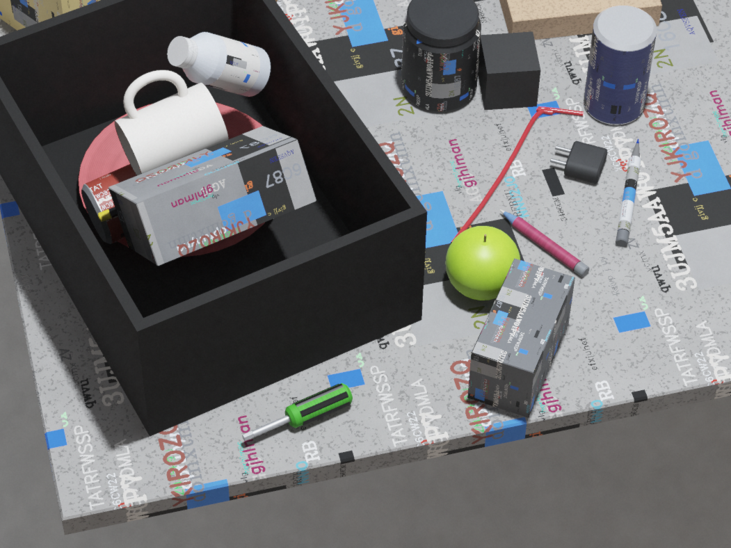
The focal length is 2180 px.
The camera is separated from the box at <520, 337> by 6.8 feet.
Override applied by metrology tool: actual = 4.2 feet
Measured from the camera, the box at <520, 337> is 4.2 feet away.
